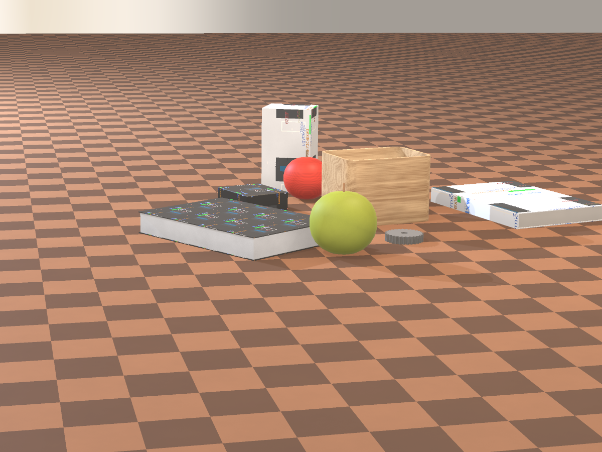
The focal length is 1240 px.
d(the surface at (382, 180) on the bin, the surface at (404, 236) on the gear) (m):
0.126
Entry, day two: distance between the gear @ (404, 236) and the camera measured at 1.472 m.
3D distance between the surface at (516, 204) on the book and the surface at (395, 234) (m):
0.223
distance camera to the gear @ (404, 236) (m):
1.472
